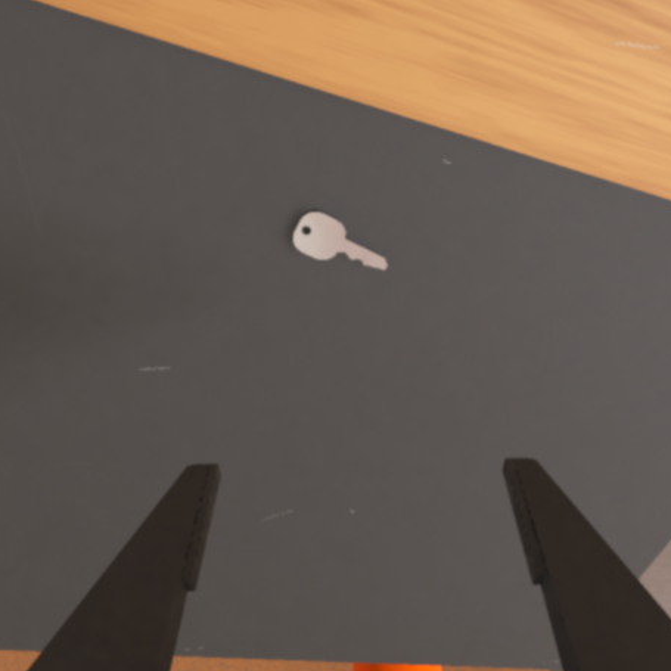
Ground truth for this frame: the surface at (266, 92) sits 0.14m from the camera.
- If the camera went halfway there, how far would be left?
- 0.07m
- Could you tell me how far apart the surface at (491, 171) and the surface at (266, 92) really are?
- 0.064m
